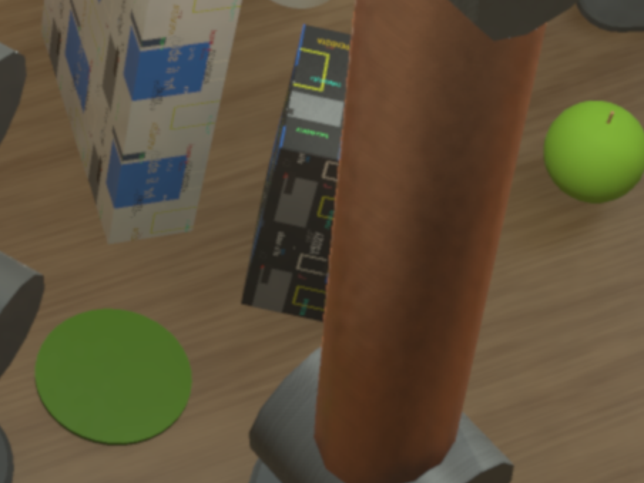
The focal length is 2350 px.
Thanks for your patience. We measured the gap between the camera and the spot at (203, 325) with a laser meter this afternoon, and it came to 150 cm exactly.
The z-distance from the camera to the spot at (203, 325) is 150 cm.
